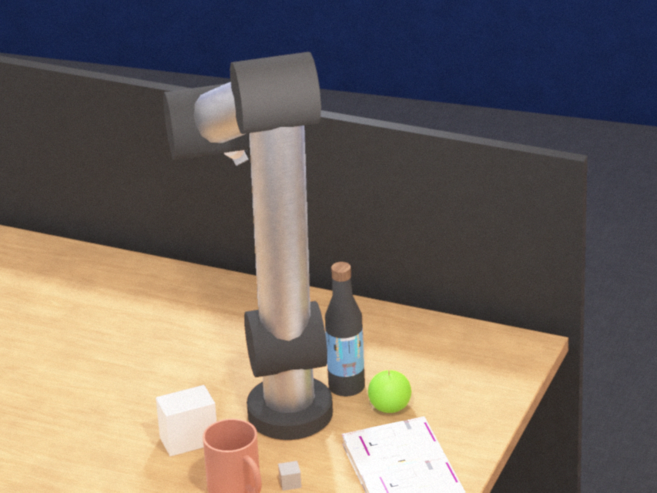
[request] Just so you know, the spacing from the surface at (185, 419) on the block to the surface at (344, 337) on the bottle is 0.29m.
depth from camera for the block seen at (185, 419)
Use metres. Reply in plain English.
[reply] The depth is 3.66m.
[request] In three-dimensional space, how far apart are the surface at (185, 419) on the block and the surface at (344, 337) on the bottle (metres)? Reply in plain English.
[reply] 0.29m, going by the figure you gave.
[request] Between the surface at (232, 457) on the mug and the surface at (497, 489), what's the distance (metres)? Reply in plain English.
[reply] I get 0.81m.
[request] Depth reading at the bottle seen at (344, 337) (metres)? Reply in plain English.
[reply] Depth: 3.74m.
